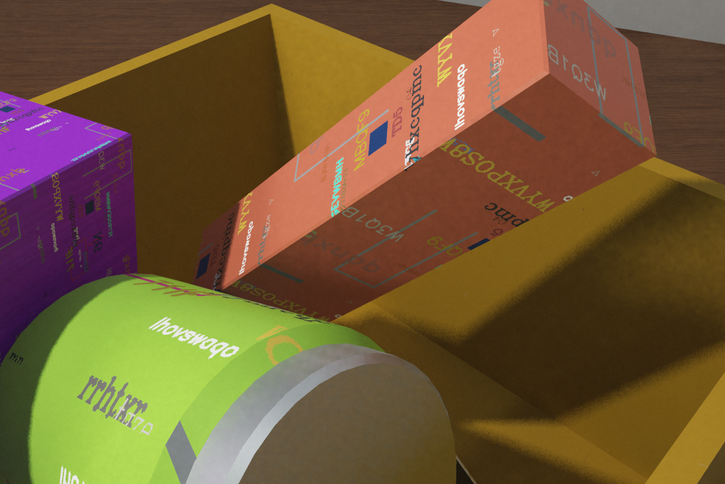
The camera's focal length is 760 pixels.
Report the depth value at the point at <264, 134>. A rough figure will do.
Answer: Roughly 0.44 meters from the viewpoint.
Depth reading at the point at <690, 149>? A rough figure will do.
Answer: 2.14 meters.
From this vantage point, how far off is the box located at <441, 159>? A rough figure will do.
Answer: Roughly 0.2 meters from the viewpoint.
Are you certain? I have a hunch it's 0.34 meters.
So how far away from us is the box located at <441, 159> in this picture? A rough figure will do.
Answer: It's roughly 0.2 meters from the lens.
